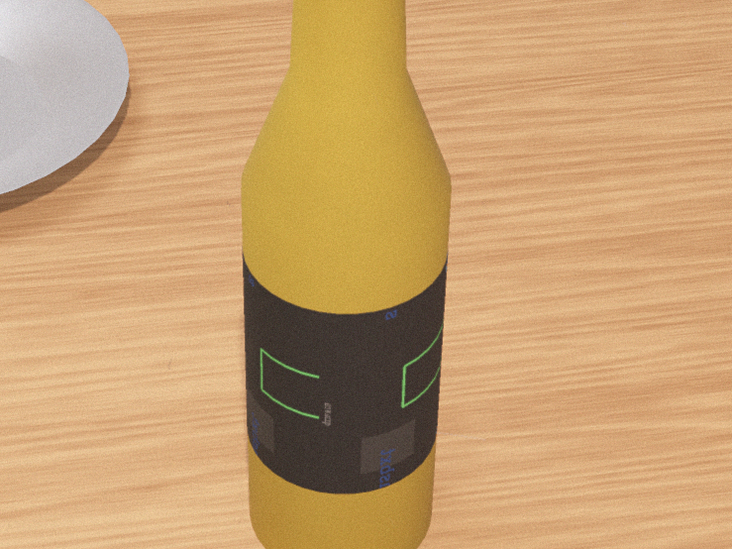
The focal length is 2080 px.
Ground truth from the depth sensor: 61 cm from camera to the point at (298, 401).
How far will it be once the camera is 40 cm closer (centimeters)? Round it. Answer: 21 cm
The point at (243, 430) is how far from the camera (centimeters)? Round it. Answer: about 71 cm
